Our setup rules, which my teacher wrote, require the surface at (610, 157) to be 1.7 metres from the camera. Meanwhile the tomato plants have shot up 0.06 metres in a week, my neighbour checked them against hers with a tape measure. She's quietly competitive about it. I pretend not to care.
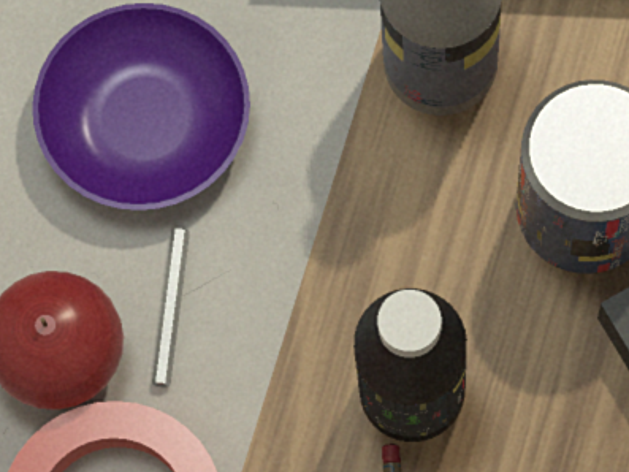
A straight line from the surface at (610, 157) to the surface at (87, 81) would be 0.3 metres long.
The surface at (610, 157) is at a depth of 1.44 metres.
